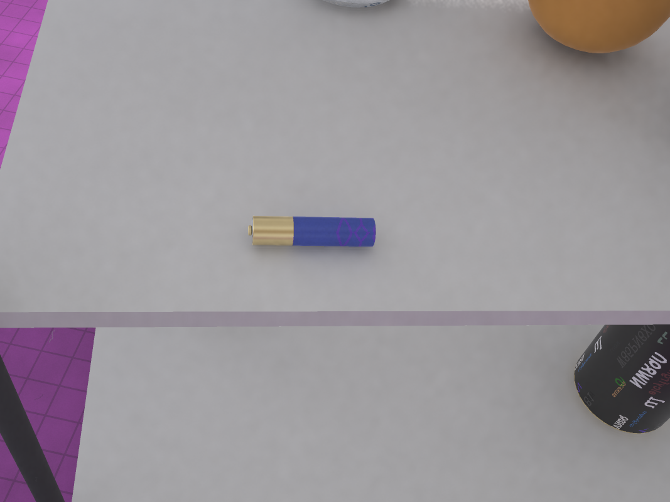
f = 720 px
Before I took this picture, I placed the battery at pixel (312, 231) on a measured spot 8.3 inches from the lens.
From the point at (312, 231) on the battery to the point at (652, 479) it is 10.7 inches.
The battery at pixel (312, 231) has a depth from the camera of 8.3 inches.
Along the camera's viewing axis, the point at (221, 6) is 11.5 inches out.
